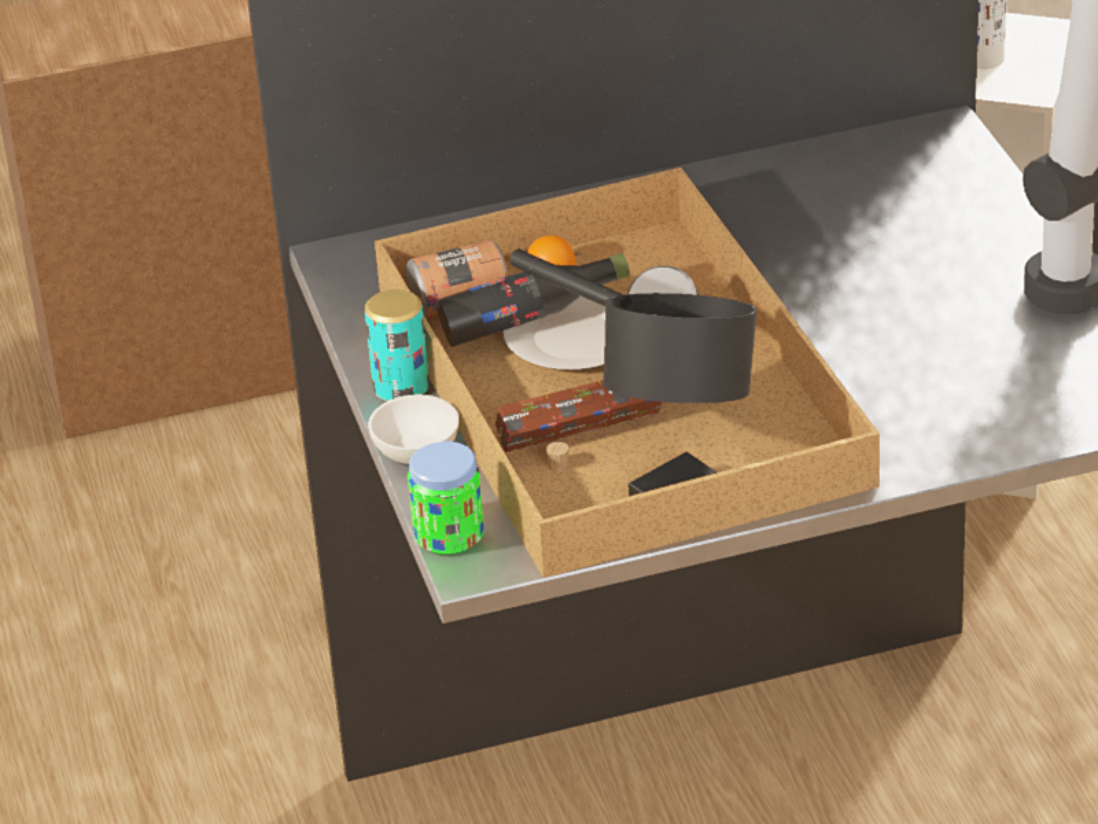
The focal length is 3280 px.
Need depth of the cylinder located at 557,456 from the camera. ~370 cm
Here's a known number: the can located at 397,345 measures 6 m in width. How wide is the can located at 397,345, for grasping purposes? Roughly 6 cm. The 6 m figure must have the wrong number or unit.
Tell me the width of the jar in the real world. ~8 cm
